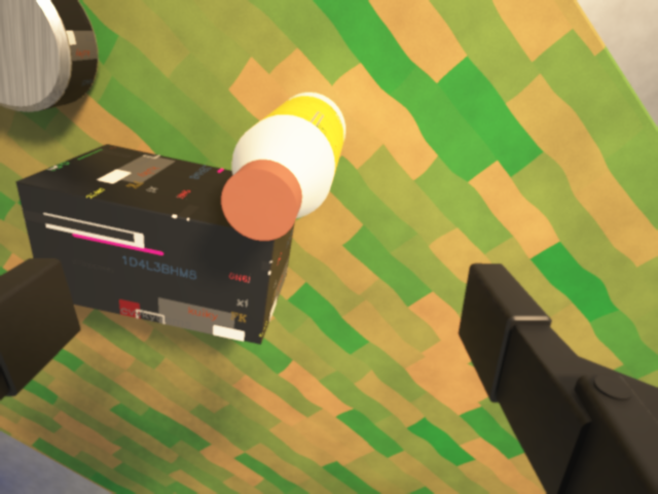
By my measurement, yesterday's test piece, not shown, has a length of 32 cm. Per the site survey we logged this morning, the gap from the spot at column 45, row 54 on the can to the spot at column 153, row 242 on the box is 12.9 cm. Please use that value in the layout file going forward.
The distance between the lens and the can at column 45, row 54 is 22.9 cm.
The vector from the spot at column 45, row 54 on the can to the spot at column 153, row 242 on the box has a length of 12.9 cm.
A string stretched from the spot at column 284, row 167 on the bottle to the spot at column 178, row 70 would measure 15.9 cm.
